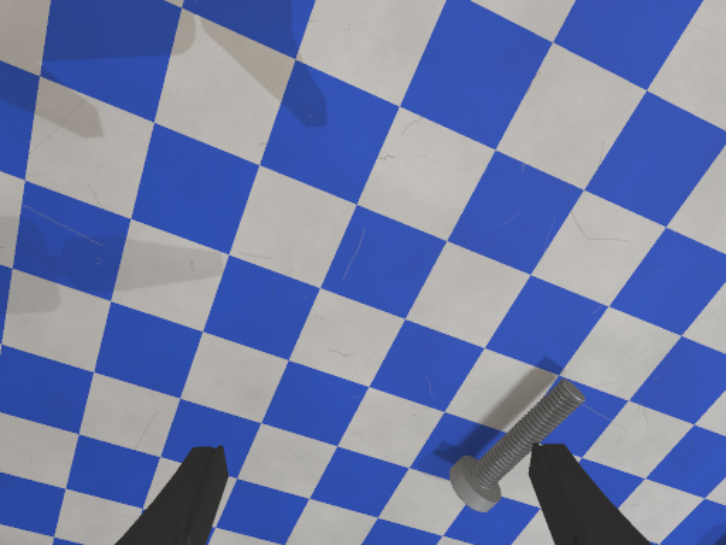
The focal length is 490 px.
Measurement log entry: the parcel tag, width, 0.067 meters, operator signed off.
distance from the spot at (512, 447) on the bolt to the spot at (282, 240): 0.168 meters.
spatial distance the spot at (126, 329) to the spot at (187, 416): 0.063 meters.
